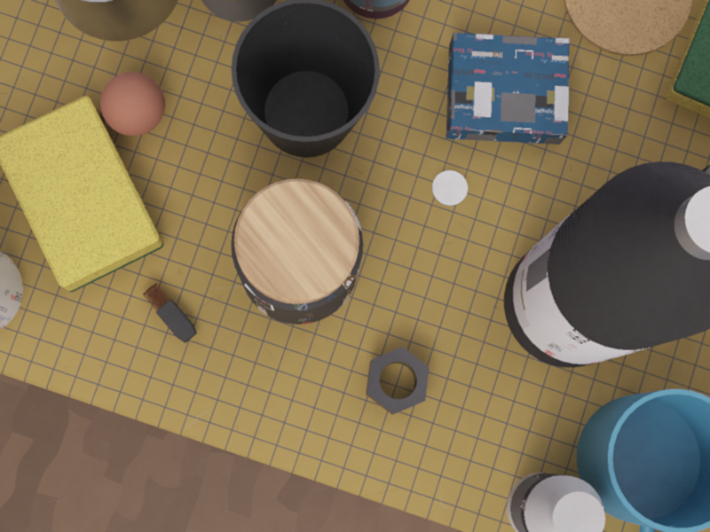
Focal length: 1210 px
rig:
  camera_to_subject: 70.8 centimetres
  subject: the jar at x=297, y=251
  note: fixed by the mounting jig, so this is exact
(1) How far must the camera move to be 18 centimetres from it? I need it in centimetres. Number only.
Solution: 52.8
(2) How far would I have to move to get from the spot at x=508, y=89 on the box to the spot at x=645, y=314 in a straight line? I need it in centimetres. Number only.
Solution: 28.1
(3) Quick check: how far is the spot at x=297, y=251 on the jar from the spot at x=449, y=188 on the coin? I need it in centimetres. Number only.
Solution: 16.3
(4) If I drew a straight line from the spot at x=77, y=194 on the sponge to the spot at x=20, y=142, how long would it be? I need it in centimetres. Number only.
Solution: 5.2
